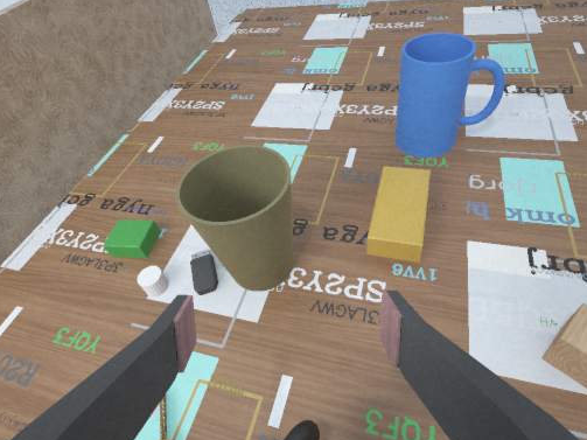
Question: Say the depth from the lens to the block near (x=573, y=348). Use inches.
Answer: Measured from the camera, the block near (x=573, y=348) is 9.1 inches away.

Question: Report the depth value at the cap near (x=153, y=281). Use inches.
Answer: The camera is separated from the cap near (x=153, y=281) by 13.1 inches.

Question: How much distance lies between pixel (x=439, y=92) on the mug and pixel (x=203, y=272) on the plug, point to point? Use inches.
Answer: The direct distance between pixel (x=439, y=92) on the mug and pixel (x=203, y=272) on the plug works out to 11.4 inches.

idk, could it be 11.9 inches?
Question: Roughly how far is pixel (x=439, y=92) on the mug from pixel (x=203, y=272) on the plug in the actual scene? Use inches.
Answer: The segment joining pixel (x=439, y=92) on the mug and pixel (x=203, y=272) on the plug has a length of 11.4 inches.

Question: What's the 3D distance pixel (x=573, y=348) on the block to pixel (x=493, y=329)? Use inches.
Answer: As the crow flies, pixel (x=573, y=348) on the block to pixel (x=493, y=329) is 2.1 inches.

